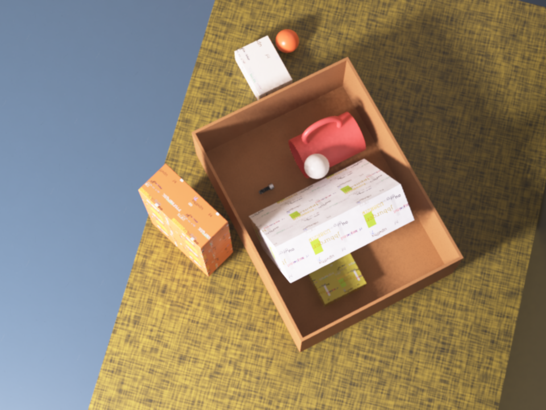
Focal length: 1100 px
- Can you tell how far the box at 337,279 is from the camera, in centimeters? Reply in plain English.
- Seen from the camera, the box at 337,279 lies at a depth of 188 cm.
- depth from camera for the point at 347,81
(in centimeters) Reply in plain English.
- The depth of the point at 347,81 is 196 cm.
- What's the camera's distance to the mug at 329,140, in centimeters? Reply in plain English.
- The mug at 329,140 sits 190 cm from the camera.
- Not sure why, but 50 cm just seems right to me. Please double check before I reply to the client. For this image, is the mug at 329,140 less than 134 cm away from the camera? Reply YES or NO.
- NO
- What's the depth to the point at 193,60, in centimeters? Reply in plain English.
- The point at 193,60 is at a depth of 287 cm.
